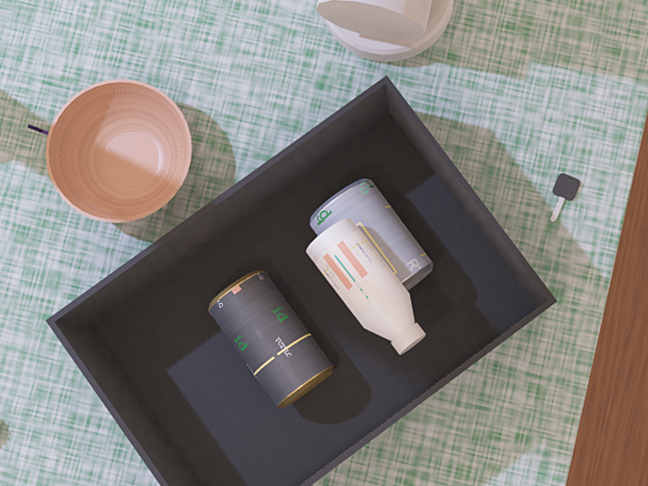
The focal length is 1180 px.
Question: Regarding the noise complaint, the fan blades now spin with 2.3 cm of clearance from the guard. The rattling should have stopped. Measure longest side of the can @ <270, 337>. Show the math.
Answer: Distance ≈ 110.7 cm
Edge pixels: (231, 283), (308, 391)
Span in pixels = √((308 − 231)² + (391 − 283)²) = 133 px
Physical span = distance × span in pixels ÷ focal length = 110.7 × 133 ÷ 1180 = 12.5 cm
